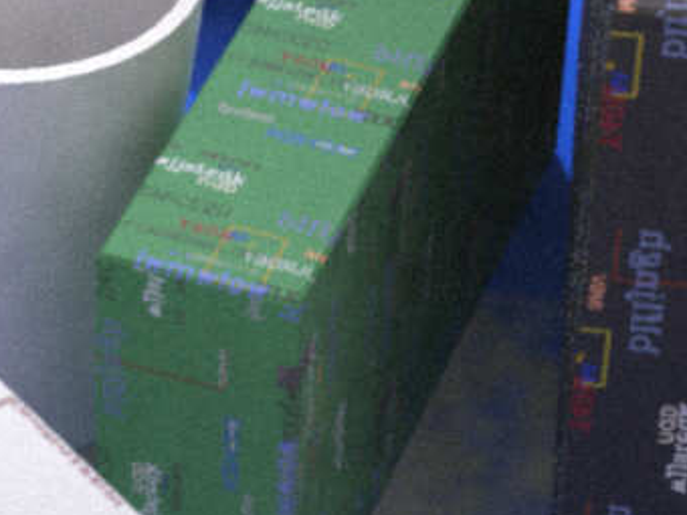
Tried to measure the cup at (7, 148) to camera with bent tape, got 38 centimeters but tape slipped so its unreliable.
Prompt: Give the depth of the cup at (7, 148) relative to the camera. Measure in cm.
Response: around 71.9 centimeters

